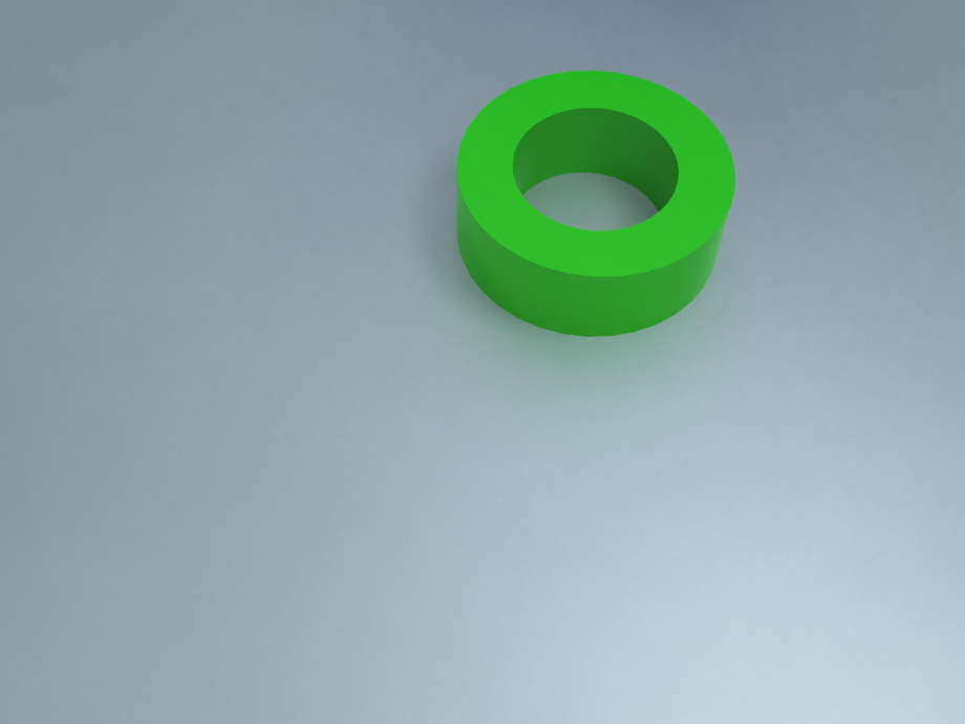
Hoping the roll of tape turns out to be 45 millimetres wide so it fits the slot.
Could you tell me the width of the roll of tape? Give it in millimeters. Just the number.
52
